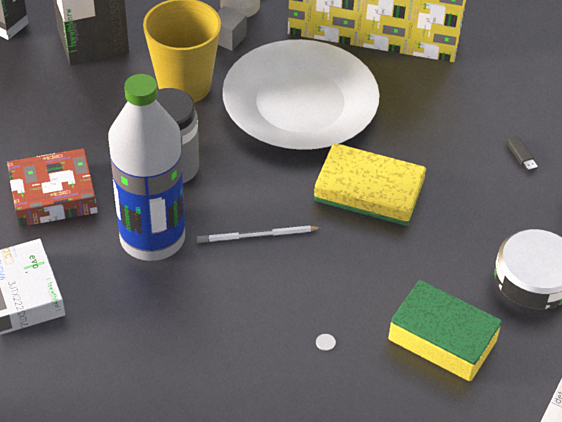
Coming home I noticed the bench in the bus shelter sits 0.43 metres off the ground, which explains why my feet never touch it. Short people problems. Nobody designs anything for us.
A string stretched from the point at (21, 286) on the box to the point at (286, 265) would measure 0.27 metres.
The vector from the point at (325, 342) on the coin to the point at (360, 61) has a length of 0.4 metres.
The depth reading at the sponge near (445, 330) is 1.23 metres.
